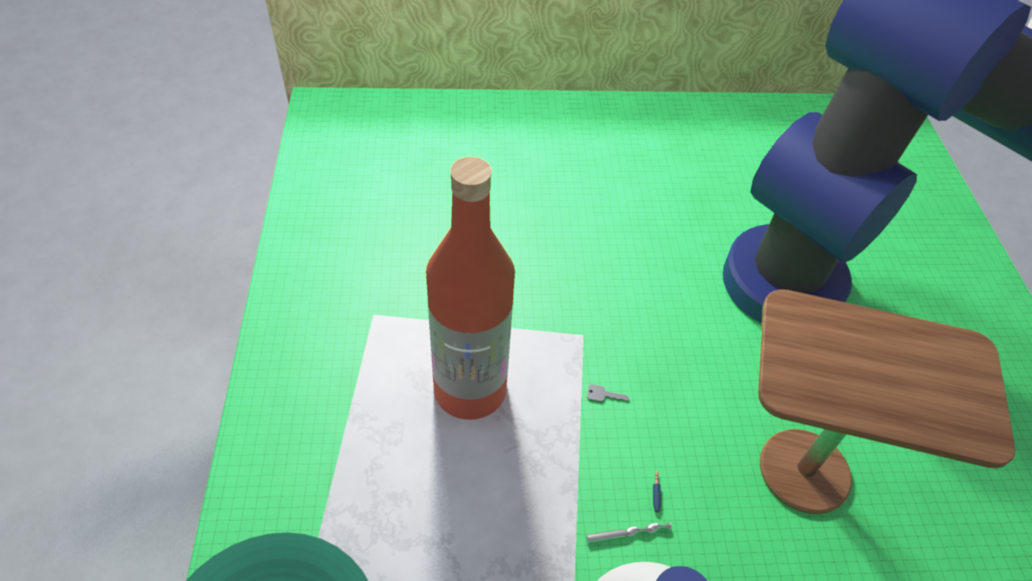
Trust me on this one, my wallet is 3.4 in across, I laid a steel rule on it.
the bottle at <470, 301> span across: 2.8 in
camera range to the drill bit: 27.6 in
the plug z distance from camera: 28.6 in
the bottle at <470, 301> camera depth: 24.6 in
